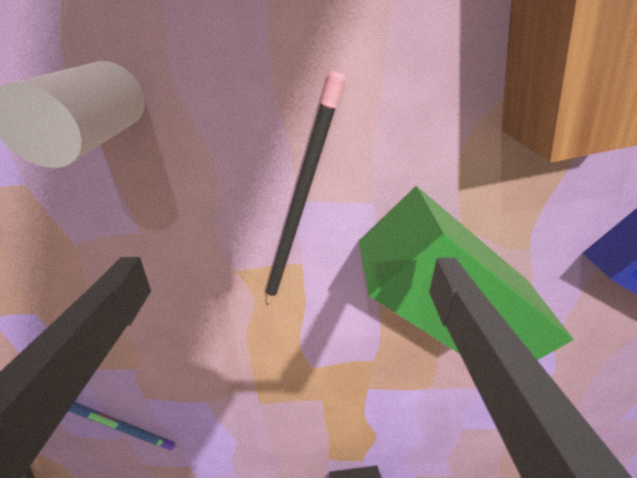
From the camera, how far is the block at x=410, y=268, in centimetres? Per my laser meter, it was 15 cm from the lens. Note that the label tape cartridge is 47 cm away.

15cm

